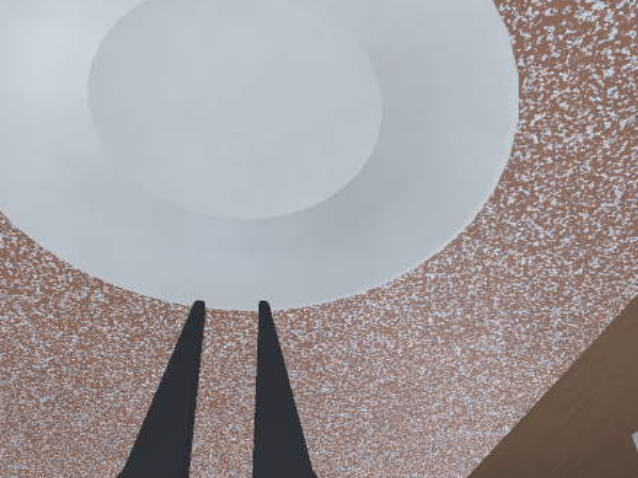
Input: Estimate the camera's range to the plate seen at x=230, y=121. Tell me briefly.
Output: Looks like 7.3 inches.
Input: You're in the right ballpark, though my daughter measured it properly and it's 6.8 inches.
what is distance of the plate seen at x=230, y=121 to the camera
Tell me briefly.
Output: Using the given value, 6.8 inches.
